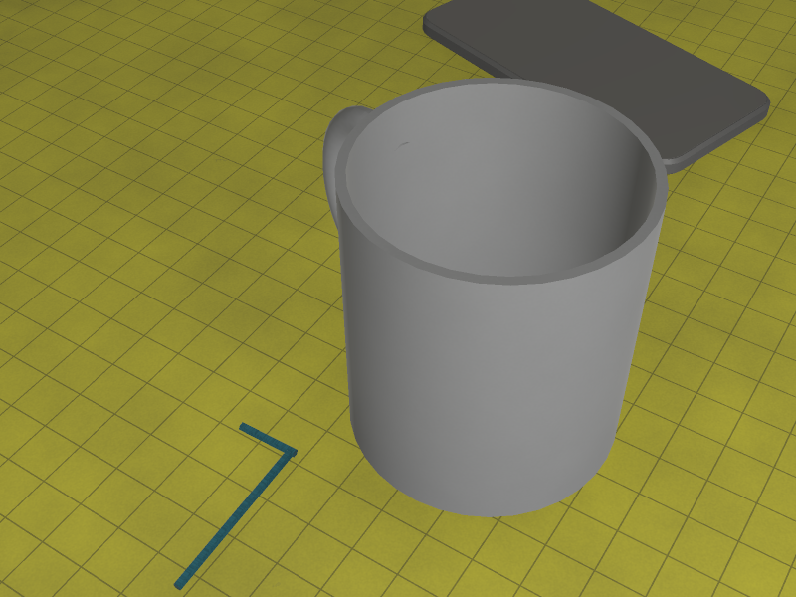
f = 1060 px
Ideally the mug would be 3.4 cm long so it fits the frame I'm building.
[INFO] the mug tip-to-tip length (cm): 13.1
